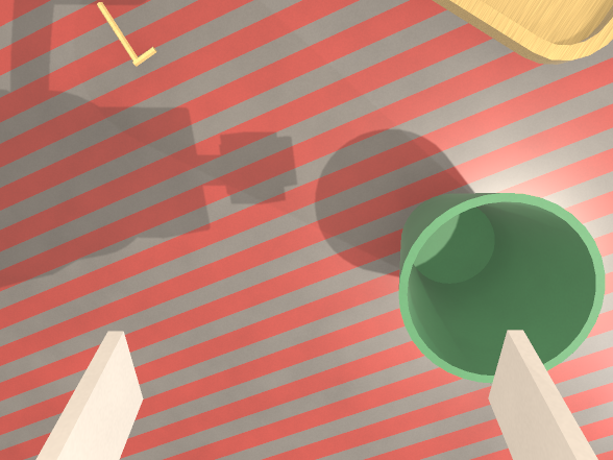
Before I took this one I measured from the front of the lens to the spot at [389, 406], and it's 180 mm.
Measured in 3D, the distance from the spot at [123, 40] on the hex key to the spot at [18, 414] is 161 mm.
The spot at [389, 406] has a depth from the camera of 180 mm.
